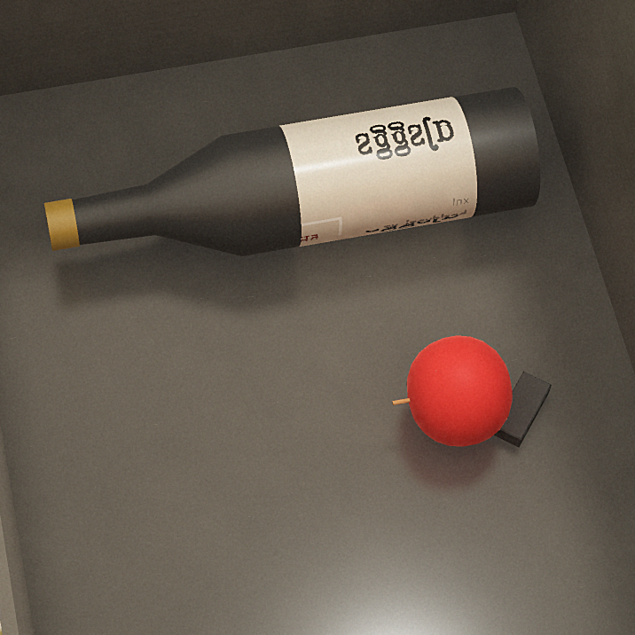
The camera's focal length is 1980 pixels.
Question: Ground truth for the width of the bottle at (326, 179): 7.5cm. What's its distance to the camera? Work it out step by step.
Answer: Physical span = 7.5 cm (given)
Endpoints: (282, 125), (303, 245)
Apparent span = √((303 - 282)² + (245 - 125)²) = 122 px
Distance = focal length · physical span / apparent span = 1980 · 7.5 / 122 = 121.7 cm
